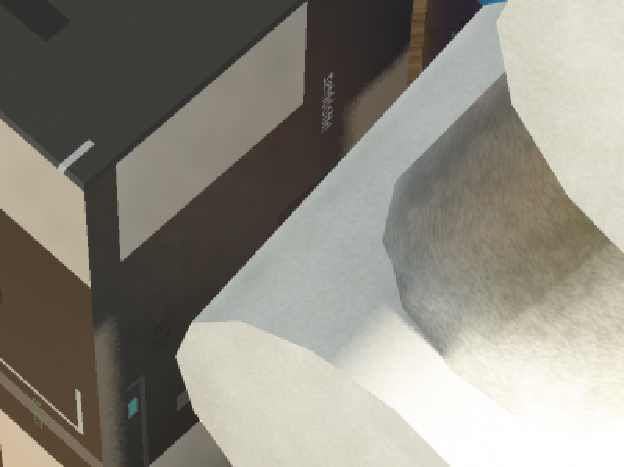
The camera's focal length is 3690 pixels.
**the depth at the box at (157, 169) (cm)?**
It's about 63.2 cm away.

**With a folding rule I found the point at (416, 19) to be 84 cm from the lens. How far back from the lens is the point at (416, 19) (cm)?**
No need to estimate: it's 84 cm.

